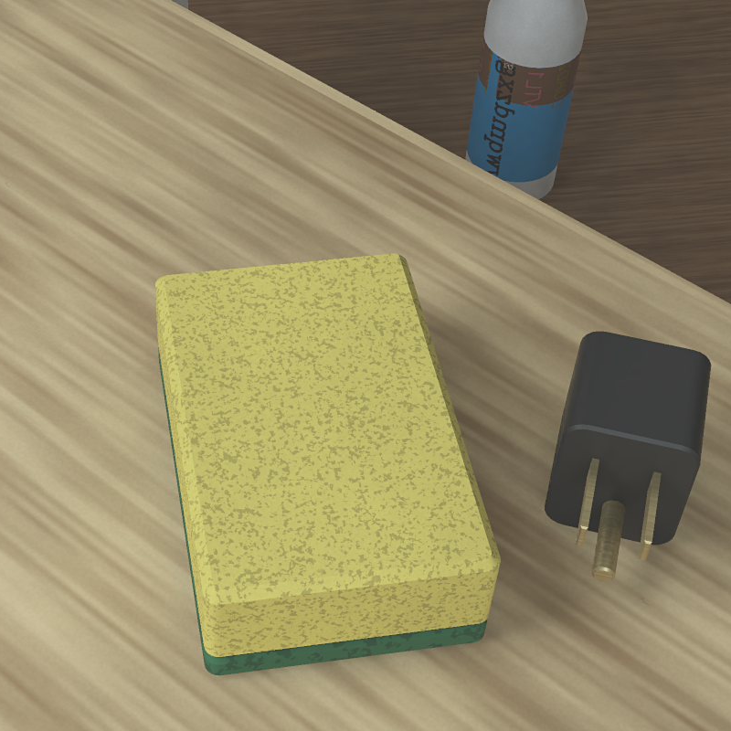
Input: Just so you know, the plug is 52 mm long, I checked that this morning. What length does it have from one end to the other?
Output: 52 mm
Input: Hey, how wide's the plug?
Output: 28 mm
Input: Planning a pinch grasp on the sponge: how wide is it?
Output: 59 mm
